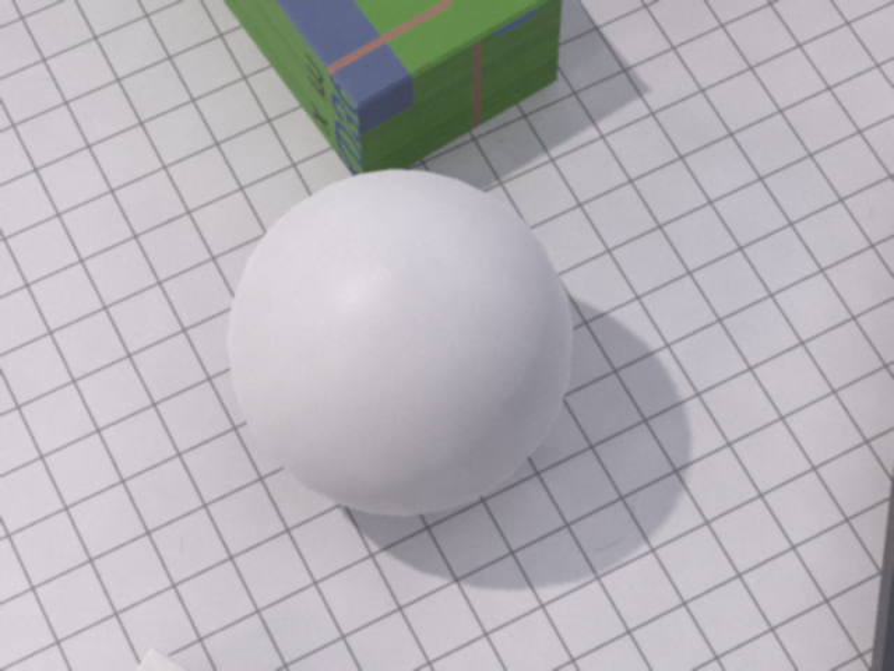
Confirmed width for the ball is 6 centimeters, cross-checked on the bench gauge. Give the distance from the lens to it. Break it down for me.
Real size = 6.0 cm (given)
Edges: (228, 332), (571, 352)
Size in the image = sqrt((571 - 228)^2 + (352 - 332)^2) = 344 px
Focal length ≈ 2170 px
Depth = focal length * real size / size in the image = 2170 * 6.0 / 344 = 37.8 cm
